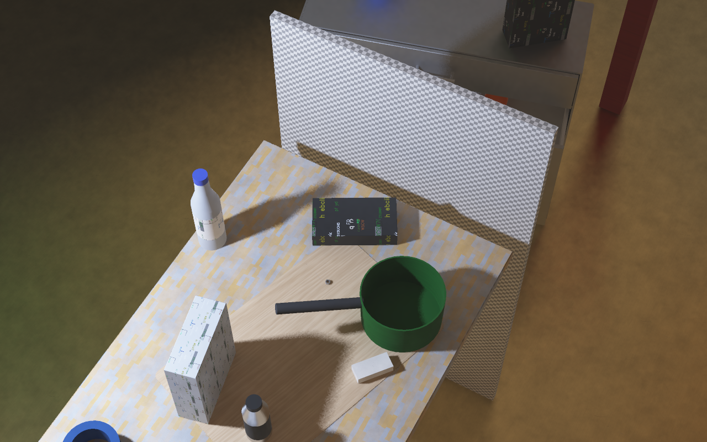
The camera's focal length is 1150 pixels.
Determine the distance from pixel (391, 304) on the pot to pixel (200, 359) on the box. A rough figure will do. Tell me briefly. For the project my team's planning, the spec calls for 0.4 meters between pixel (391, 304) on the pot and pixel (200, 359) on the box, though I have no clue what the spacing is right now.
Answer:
Between pixel (391, 304) on the pot and pixel (200, 359) on the box, the distance is 0.5 meters.
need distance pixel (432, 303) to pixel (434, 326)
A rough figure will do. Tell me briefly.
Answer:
Going straight from pixel (432, 303) to pixel (434, 326) covers 0.1 meters.
